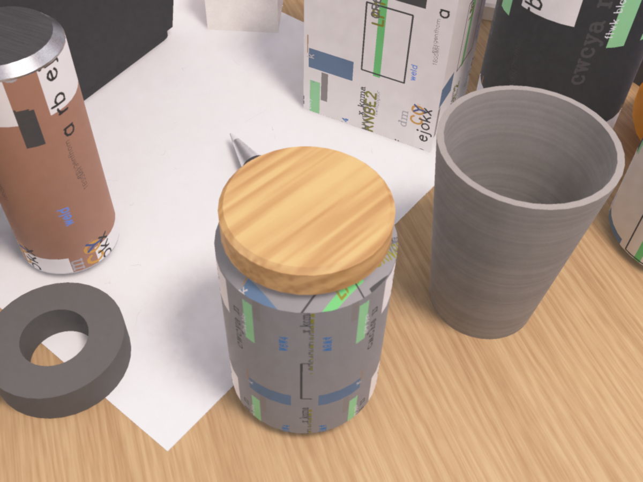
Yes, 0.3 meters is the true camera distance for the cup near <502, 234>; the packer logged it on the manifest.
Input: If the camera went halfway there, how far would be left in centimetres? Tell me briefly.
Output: That would be 15 centimeters.
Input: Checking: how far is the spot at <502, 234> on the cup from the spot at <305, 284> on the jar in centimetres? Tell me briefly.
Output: I get 9.6 centimeters.
